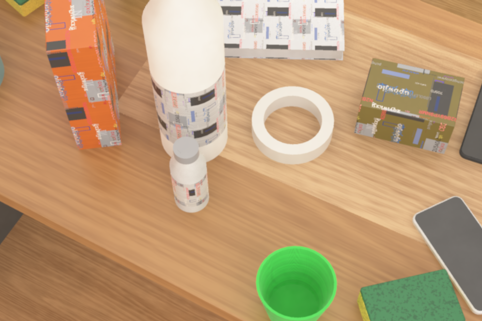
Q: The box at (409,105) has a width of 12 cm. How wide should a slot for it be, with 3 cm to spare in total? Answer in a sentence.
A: It works out to 15 cm.
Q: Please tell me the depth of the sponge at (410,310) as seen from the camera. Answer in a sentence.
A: The camera is 97.3 cm from the sponge at (410,310).
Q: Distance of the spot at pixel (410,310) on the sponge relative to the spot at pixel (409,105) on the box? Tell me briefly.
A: Straight line: 26.7 cm.
